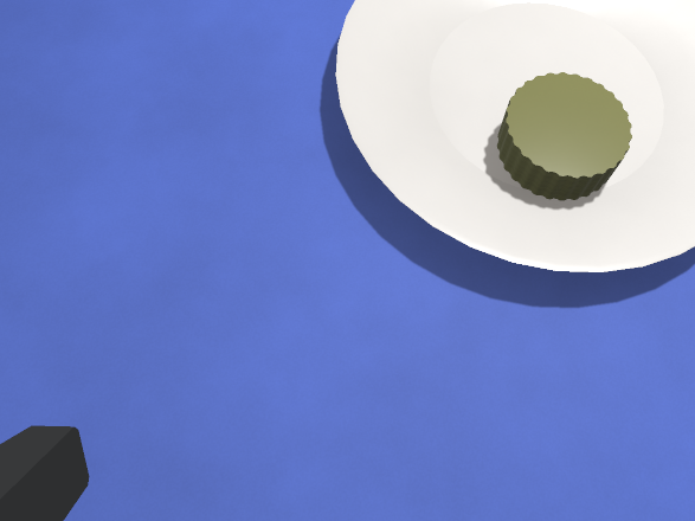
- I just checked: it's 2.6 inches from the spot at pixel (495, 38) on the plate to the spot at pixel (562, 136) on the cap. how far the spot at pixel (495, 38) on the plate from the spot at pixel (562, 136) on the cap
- 2.6 inches
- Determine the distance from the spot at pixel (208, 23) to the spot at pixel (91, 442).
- 6.7 inches
